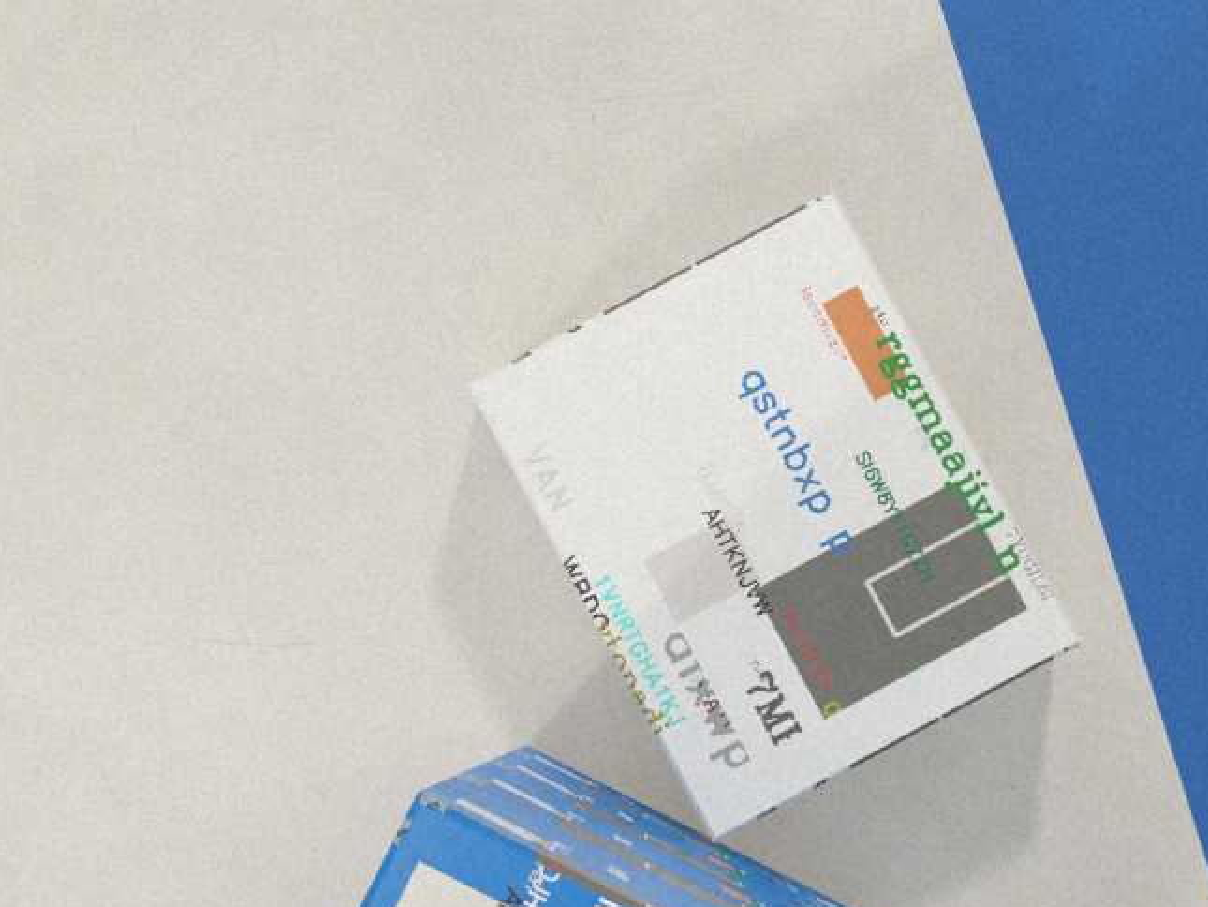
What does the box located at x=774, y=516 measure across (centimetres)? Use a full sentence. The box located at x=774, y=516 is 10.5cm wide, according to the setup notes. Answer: The physical width of the box located at x=774, y=516 comes out to 10.5cm.
